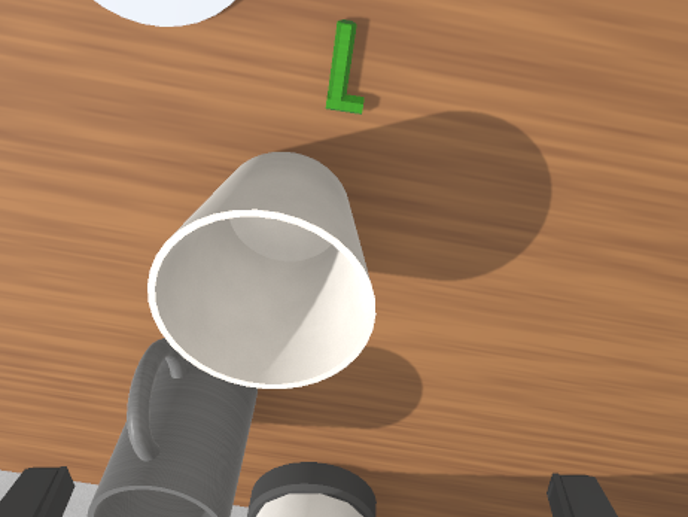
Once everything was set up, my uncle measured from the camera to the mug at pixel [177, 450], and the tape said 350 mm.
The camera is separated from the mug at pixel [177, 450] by 350 mm.
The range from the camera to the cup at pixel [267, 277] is 361 mm.
